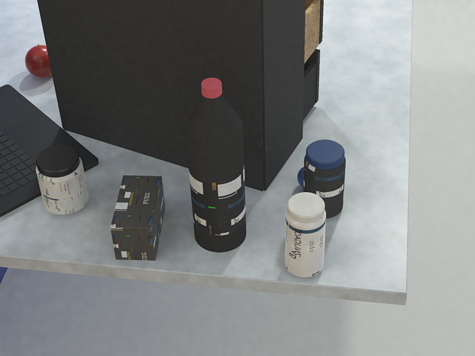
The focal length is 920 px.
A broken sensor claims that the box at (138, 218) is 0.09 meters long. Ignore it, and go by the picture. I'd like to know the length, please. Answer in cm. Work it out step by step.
Distance ≈ 152.5 cm
Edges: (130, 259), (145, 175)
Span in the image = sqrt((145 - 130)^2 + (259 - 175)^2) = 85 px
True span = distance * span in the image / focal length = 152.5 * 85 / 920 = 14.1 cm
